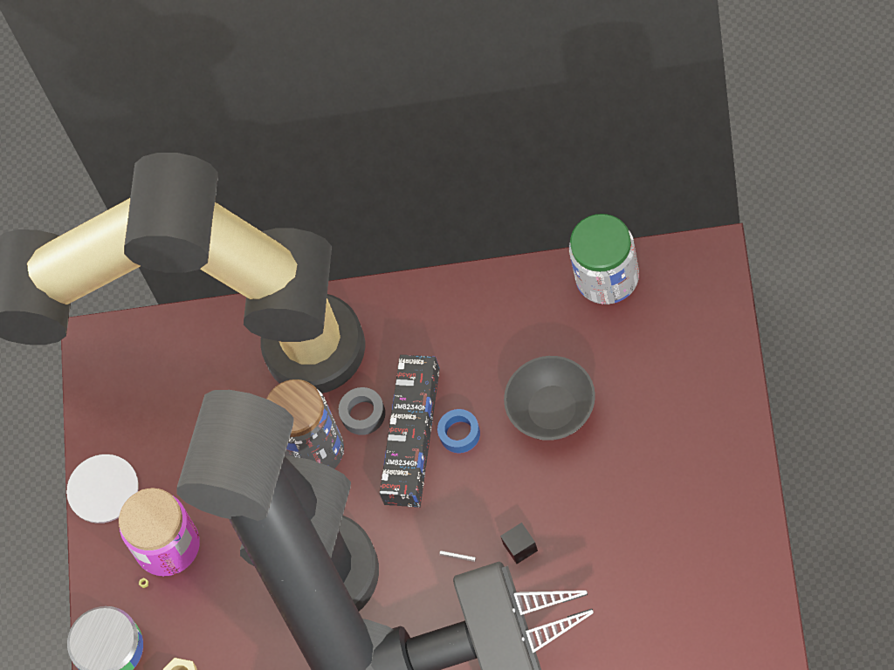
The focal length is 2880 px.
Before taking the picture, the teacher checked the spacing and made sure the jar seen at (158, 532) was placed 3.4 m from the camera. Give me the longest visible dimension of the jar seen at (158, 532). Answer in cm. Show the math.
Distance from the camera = 340.0 cm, as given
Endpoints: (134, 493), (181, 570)
Apparent size = √((181 − 134)² + (570 − 493)²) = 90 px
Actual size = distance from the camera × apparent size / focal length = 340.0 × 90 / 2880 = 10.6 cm
